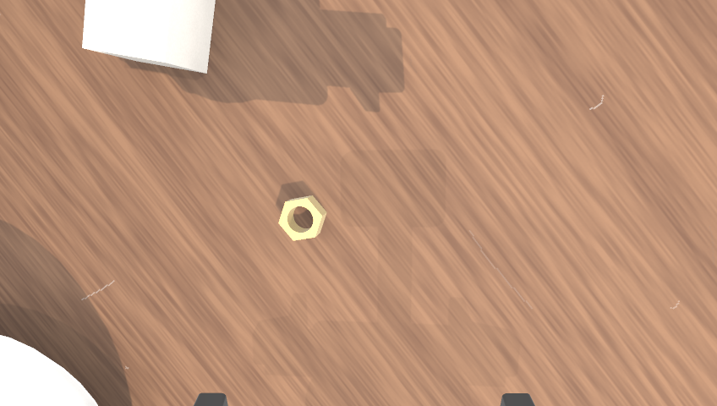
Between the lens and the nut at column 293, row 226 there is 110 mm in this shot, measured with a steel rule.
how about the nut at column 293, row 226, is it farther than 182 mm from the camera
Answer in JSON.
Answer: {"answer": false}
